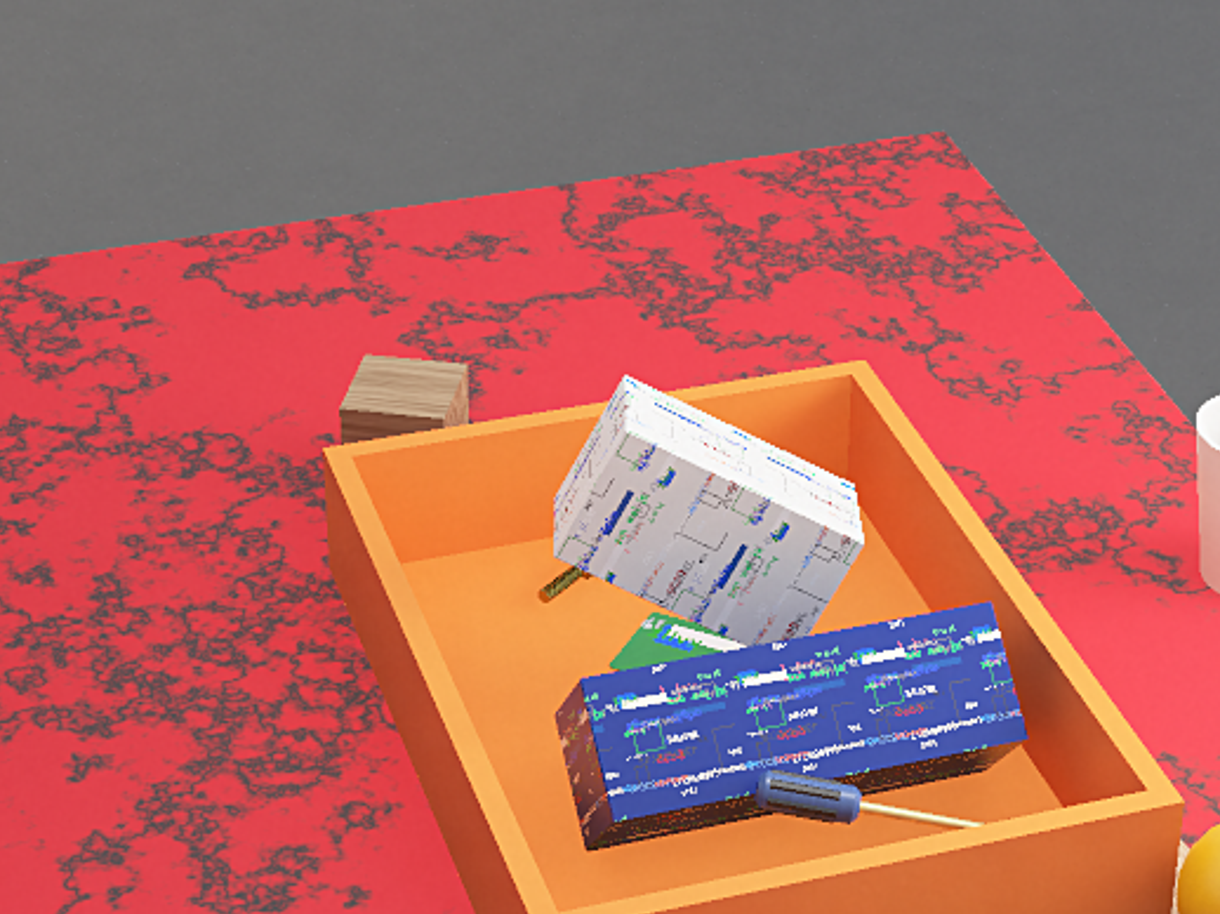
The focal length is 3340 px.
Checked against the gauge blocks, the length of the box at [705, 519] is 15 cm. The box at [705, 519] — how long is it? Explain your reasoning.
Physical size = 15.0 cm (as stated)
No estimate is needed, so the answer is 15.0 cm.
